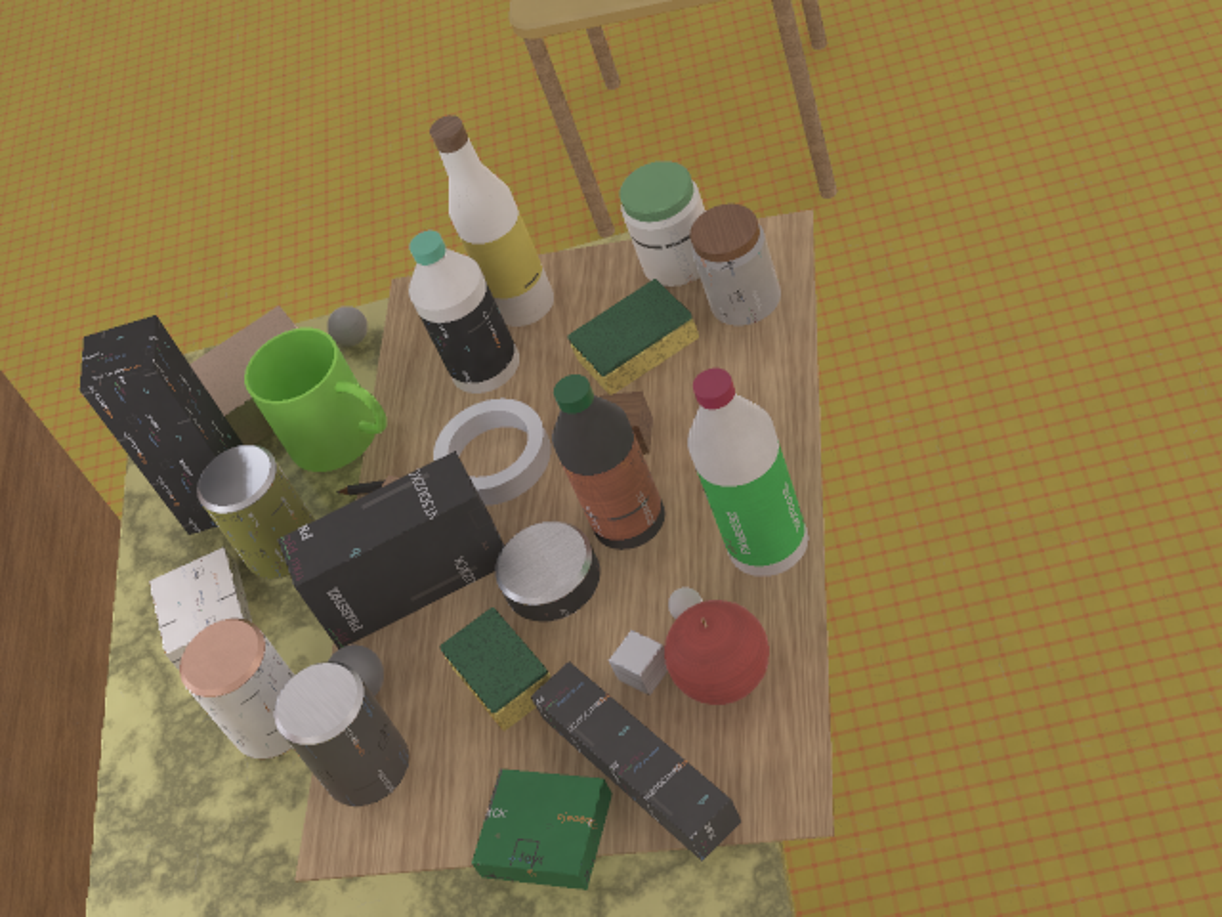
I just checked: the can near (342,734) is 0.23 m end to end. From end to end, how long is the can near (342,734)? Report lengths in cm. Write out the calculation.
True span = 23.0 cm, as given
So the length is 23.0 cm.
